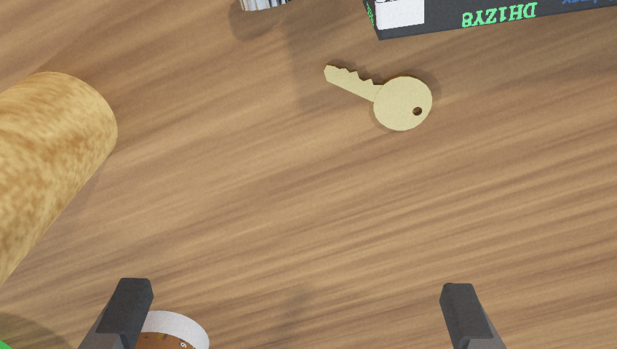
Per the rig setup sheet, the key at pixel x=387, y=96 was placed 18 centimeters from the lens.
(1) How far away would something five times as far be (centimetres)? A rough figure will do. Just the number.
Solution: 90
